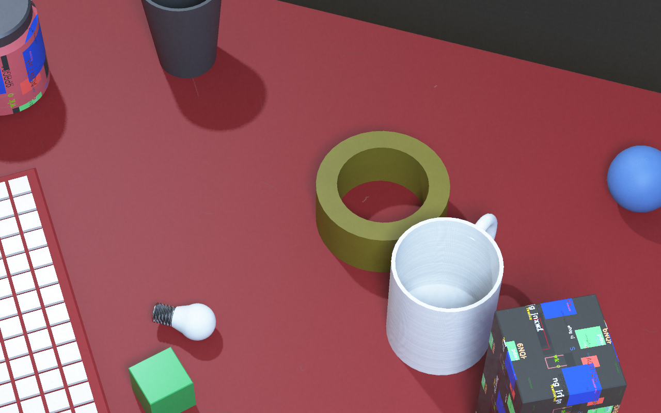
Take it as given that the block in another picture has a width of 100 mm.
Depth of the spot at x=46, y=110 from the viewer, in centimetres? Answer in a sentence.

The spot at x=46, y=110 is at a depth of 141 cm.

